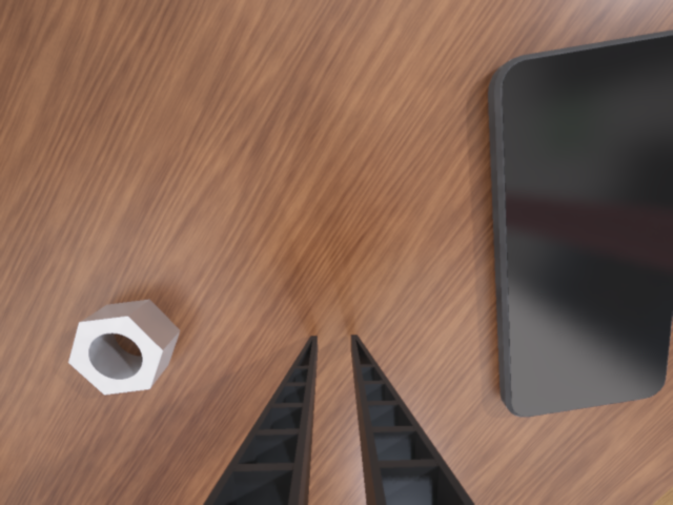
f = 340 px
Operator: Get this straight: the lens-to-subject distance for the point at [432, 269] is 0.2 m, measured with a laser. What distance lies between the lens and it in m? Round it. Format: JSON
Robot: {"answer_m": 0.2}
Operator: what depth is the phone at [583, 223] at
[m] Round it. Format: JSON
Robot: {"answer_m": 0.18}
